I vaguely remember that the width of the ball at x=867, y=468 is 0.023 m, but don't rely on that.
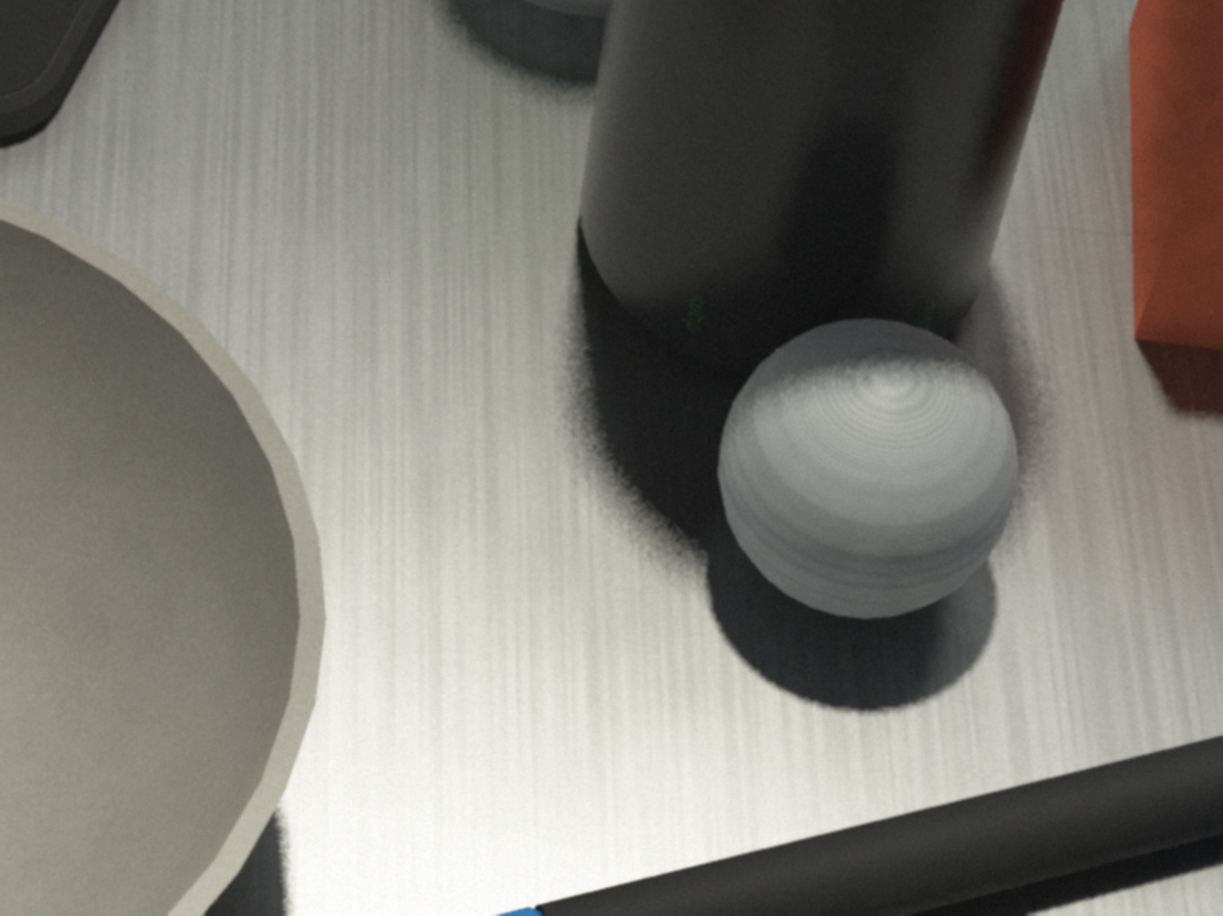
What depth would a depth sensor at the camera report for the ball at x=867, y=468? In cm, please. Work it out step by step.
Physical size ≈ 3.9 cm
Opposite edges: (762, 573), (974, 361)
Apparent size = √((974 - 762)² + (573 - 361)²) = 300 px
Focal length ≈ 3650 px
Depth = focal length × physical size / apparent size = 3650 × 3.9 / 300 = 47.5 cm
